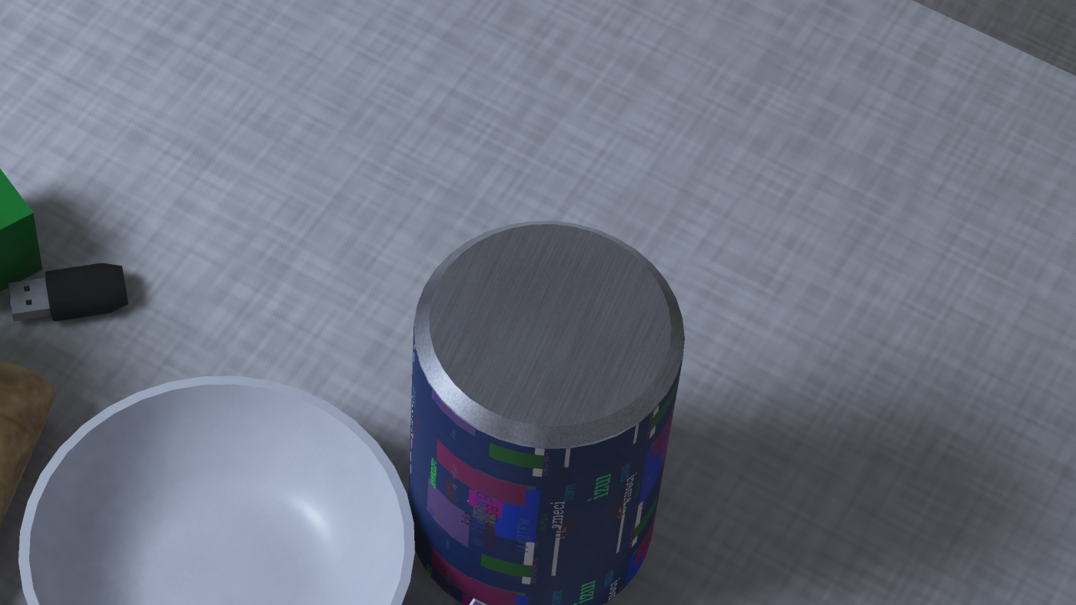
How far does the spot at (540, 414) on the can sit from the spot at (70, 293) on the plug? ~20.2 cm.
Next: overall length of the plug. ~3.6 cm.
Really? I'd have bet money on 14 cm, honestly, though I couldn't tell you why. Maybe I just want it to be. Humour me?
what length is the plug ~3.6 cm.
